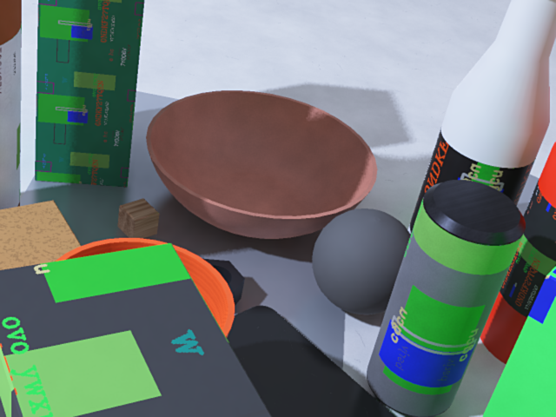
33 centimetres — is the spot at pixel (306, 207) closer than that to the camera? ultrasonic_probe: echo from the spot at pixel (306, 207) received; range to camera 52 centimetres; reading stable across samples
No

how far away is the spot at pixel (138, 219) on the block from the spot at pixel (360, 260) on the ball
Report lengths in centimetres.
12 centimetres

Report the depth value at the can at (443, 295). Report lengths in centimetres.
36.2 centimetres

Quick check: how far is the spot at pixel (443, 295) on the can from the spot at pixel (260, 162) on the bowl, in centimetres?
21.1 centimetres

